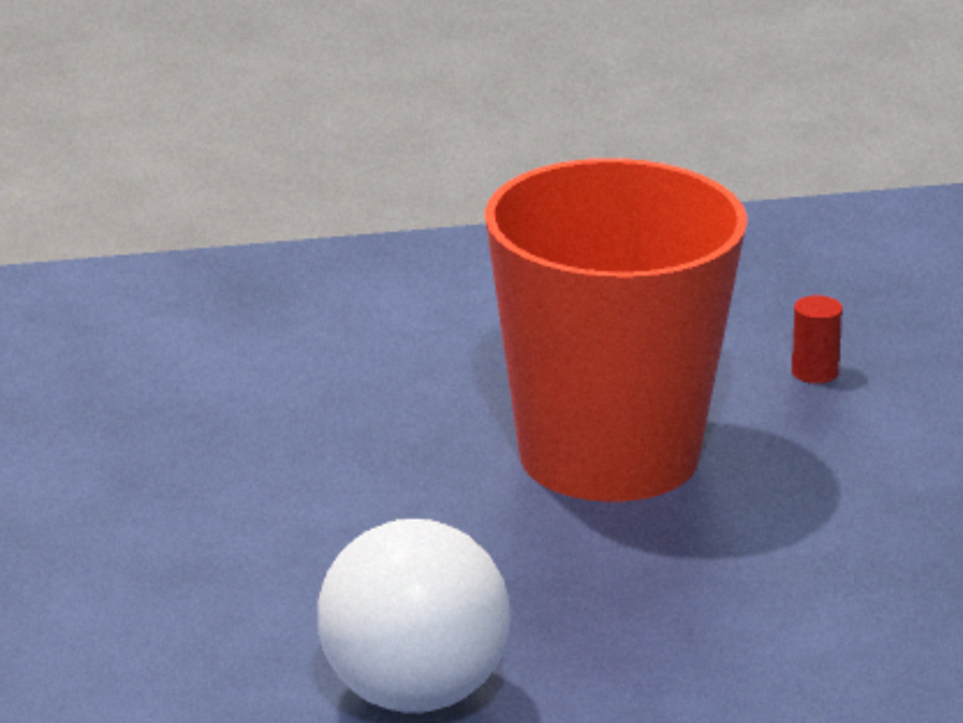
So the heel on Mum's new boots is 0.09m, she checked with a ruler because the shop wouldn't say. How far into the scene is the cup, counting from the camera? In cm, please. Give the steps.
True span ~ 11.0 cm
Edge pixels: (616, 158), (616, 499)
Span in the image = 499 - 158 = 341 px
Focal length ~ 5420 px
Depth = focal length * true span / span in the image = 5420 * 11.0 / 341 = 174.8 cm
